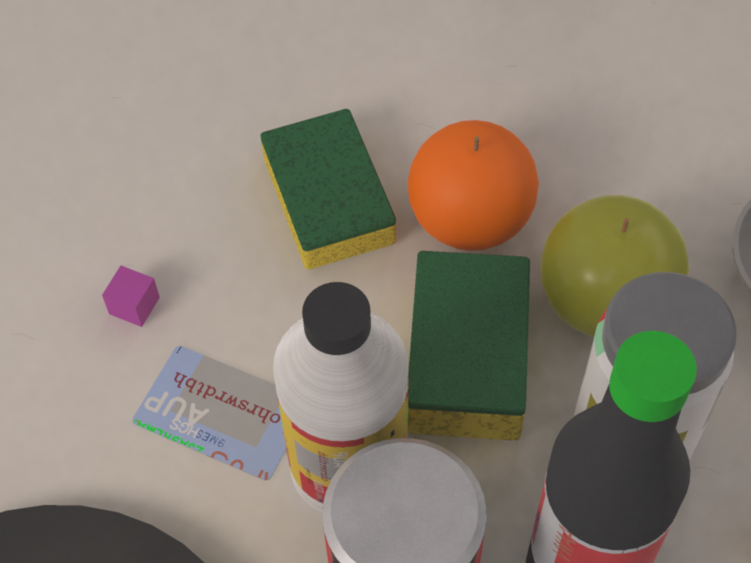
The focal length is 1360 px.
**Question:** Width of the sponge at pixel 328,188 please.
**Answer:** 60 millimeters

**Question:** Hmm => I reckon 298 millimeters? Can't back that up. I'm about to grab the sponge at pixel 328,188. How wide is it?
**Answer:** 60 millimeters

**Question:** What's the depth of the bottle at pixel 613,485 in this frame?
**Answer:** 557 millimeters

